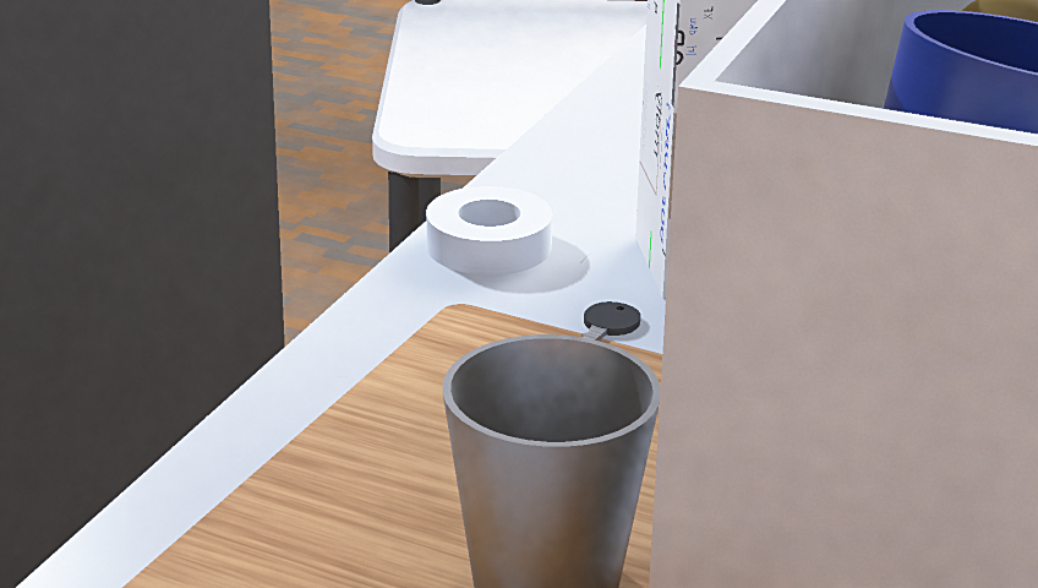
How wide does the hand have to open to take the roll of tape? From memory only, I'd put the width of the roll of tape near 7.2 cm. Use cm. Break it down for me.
Distance from the camera ≈ 98.4 cm
Edges: (426, 230), (551, 230)
Span in pixels = 551 - 426 = 125 px
Focal length ≈ 1960 px
Actual span = distance from the camera · span in pixels / focal length = 98.4 · 125 / 1960 = 6.3 cm
